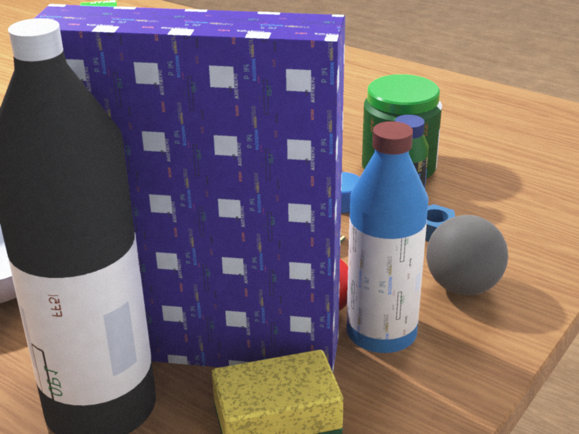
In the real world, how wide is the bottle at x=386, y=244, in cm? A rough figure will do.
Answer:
6 centimetres
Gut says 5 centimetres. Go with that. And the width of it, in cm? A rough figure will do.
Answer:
6 centimetres
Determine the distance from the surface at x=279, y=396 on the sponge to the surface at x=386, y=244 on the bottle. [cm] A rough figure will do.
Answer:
14 centimetres
